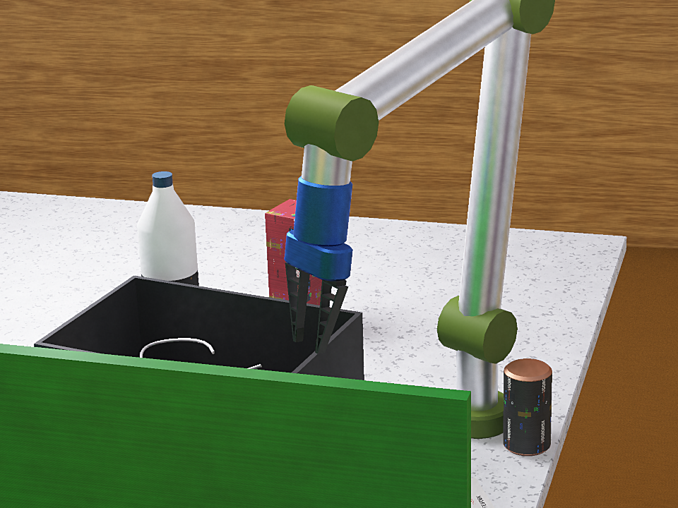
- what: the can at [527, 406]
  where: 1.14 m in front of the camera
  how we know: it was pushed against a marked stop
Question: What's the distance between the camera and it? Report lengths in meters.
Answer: 1.14 m

